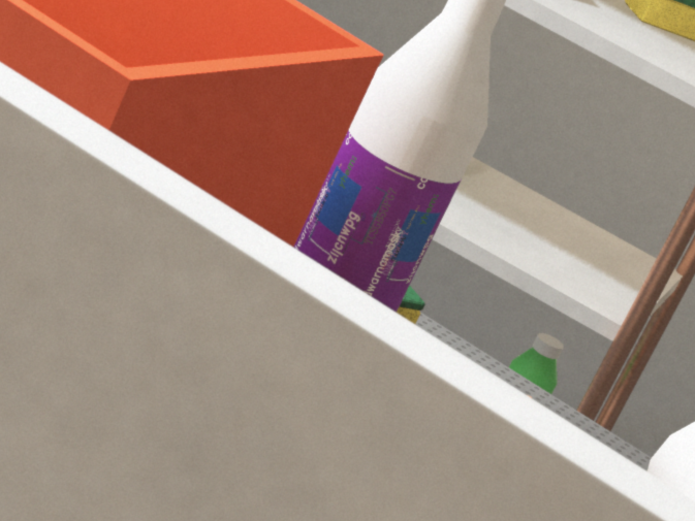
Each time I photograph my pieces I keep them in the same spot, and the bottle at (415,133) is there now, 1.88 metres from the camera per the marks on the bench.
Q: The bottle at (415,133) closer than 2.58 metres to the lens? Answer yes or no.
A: yes
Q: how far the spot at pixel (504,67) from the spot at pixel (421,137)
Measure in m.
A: 4.72 metres
